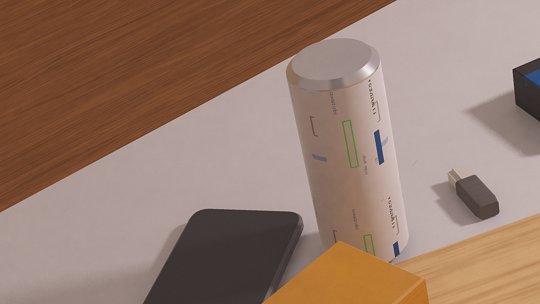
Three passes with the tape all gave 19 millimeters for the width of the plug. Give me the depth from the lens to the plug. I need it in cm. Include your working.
Real size = 1.9 cm, as given
Edges: (462, 201), (483, 183)
Apparent size = √((483 − 462)² + (201 − 183)²) = 28 px
Focal length ≈ 1270 px
Distance from the camera = focal length × real size / apparent size = 1270 × 1.9 / 28 = 86.2 cm
